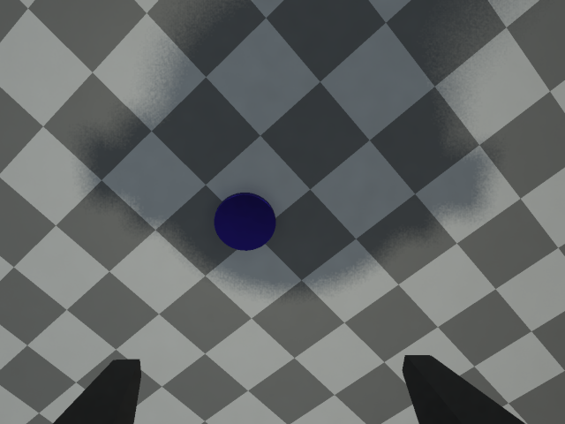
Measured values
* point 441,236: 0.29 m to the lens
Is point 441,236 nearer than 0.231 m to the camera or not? Nope.
